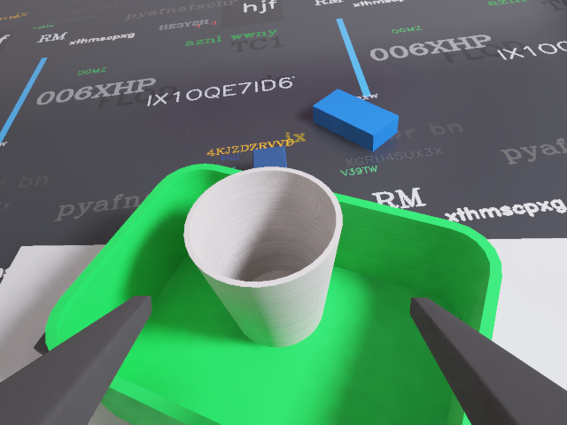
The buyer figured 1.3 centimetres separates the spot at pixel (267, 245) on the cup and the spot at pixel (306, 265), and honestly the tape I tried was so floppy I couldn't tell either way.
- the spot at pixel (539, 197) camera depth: 34.9 centimetres
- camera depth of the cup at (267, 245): 30.1 centimetres
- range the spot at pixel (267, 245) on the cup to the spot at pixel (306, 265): 2.8 centimetres
